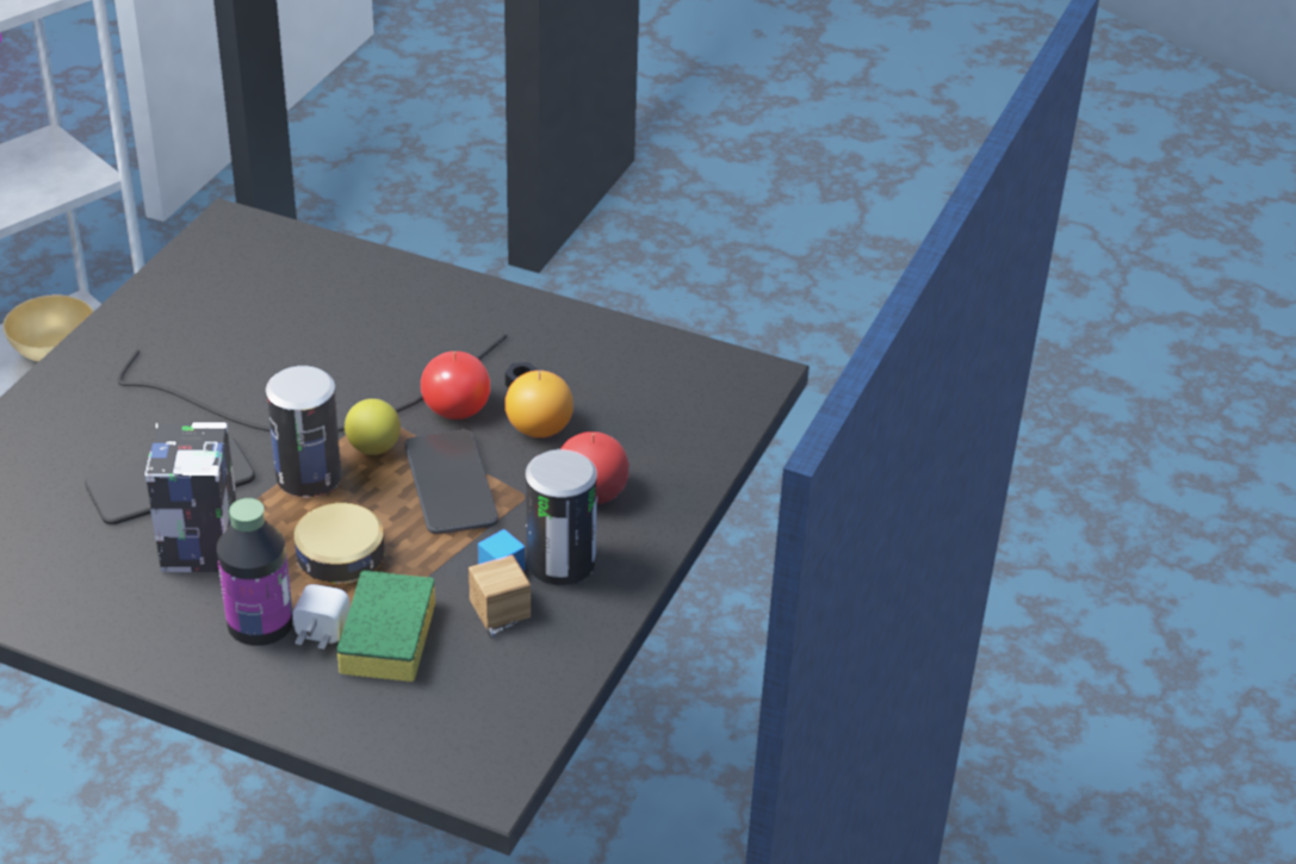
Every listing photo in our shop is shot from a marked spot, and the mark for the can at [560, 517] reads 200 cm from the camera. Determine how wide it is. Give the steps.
Depth = 200.0 cm (as stated)
Endpoints: (526, 518), (595, 518)
Apparent size = 595 - 526 = 69 px
Focal length ~ 2130 px
Physical size = depth * apparent size / focal length = 200.0 * 69 / 2130 = 6.5 cm
